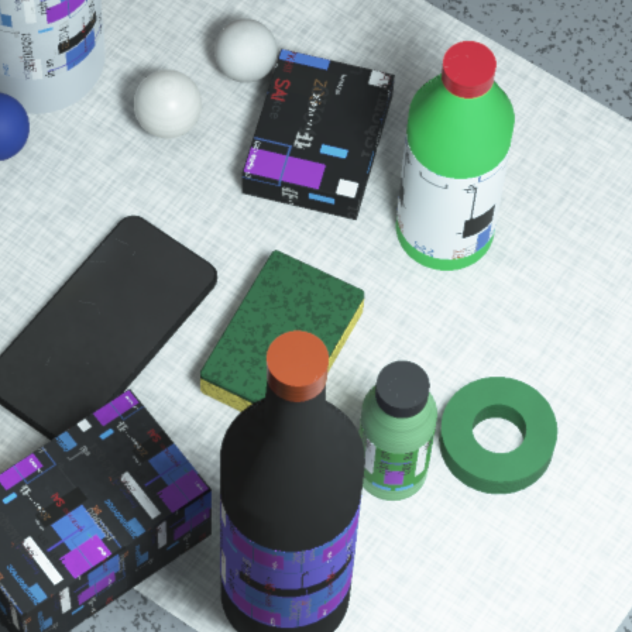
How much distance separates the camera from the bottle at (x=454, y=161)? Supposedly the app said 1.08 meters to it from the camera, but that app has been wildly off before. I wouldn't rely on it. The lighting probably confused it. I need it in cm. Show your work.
Physical size ≈ 6.0 cm
Endpoints: (405, 147), (507, 164)
Apparent size = √((507 − 405)² + (164 − 147)²) = 103 px
Focal length ≈ 2700 px
Depth = focal length × physical size ÷ apparent size = 2700 × 6.0 ÷ 103 = 157.3 cm
